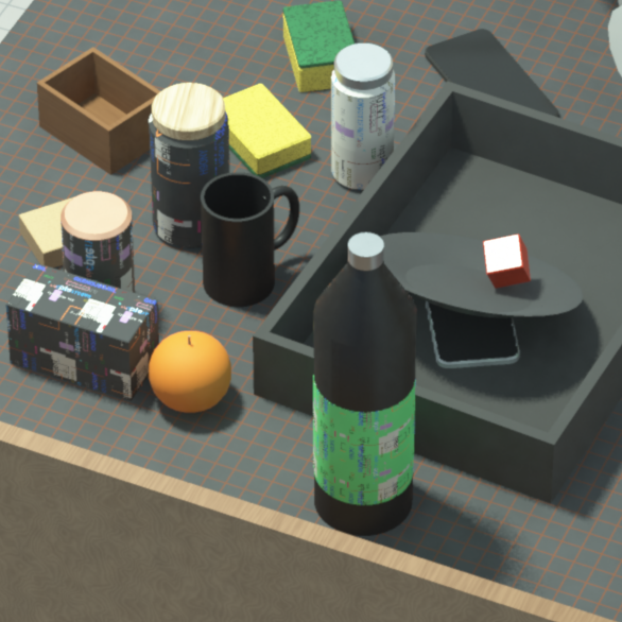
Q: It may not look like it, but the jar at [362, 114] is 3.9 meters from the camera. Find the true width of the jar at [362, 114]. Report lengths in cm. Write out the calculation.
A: Depth = 390.0 cm (from the question)
Opposite edges: (333, 116), (394, 117)
Size in pixels = √((394 − 333)² + (117 − 116)²) = 61 px
Focal length ≈ 4180 px
True size = depth × size in pixels ÷ focal length = 390.0 × 61 ÷ 4180 = 5.7 cm
